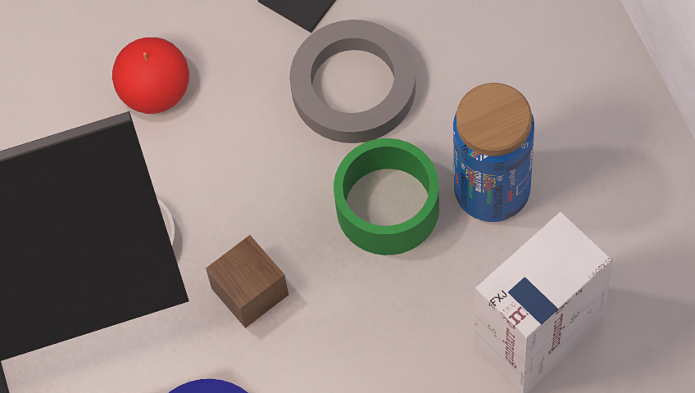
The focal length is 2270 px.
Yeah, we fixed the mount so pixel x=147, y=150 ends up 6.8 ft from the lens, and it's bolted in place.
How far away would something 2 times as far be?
It works out to 13.6 ft.
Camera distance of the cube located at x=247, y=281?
It's 6.4 ft away.
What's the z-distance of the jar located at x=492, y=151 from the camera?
The camera is 6.2 ft from the jar located at x=492, y=151.
